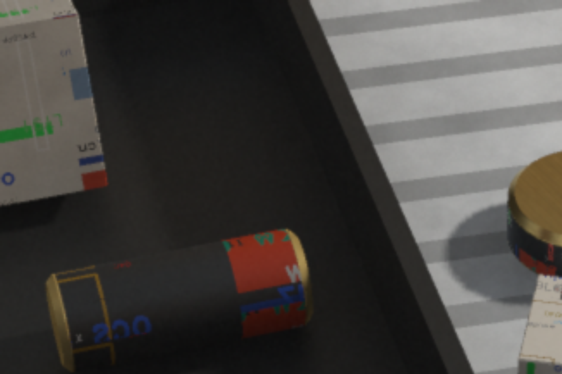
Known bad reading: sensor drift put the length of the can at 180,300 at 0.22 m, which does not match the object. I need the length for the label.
Around 0.14 m, longest side.

